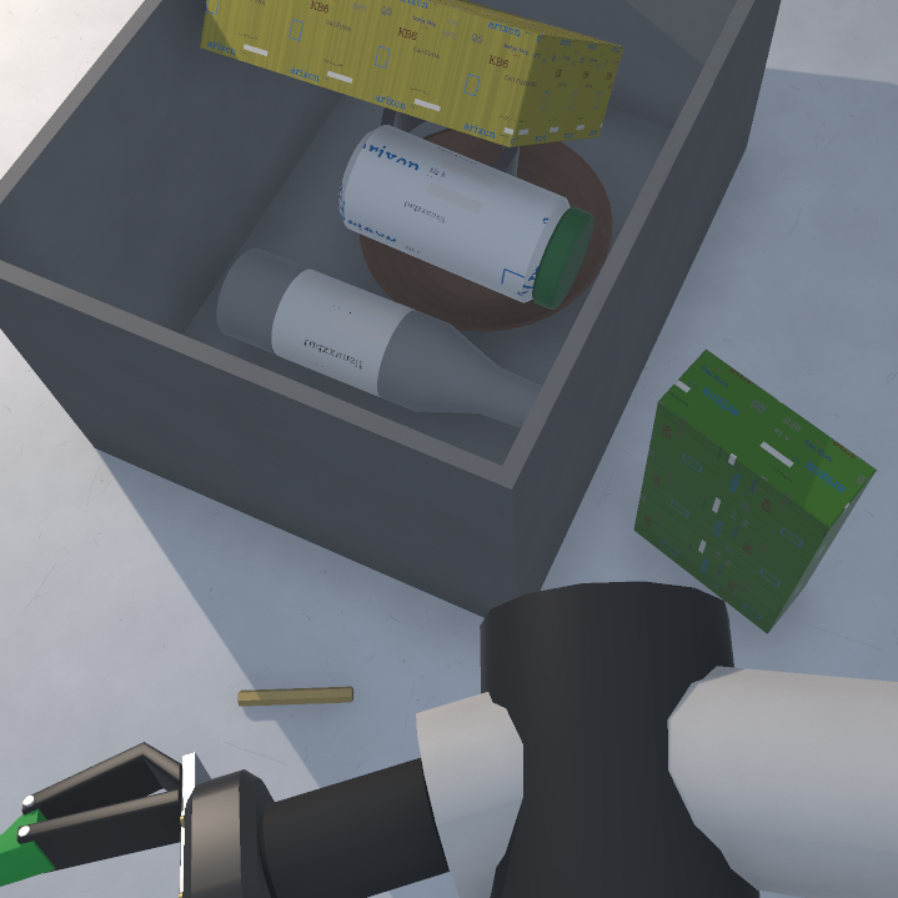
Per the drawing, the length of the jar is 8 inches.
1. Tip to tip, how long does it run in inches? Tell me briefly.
8 inches.
